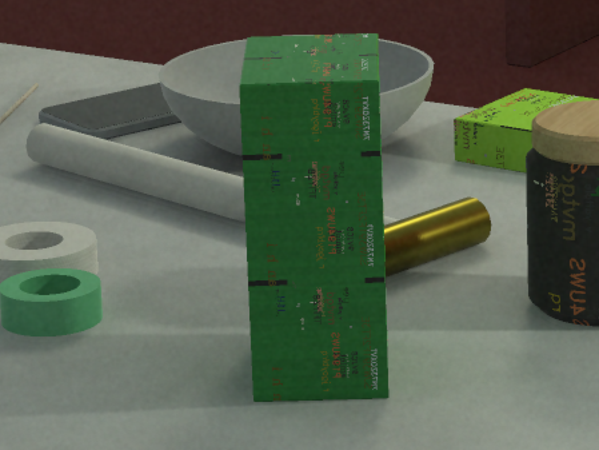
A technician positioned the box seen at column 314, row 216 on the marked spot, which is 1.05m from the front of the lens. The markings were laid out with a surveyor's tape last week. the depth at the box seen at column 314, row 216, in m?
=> 1.05m
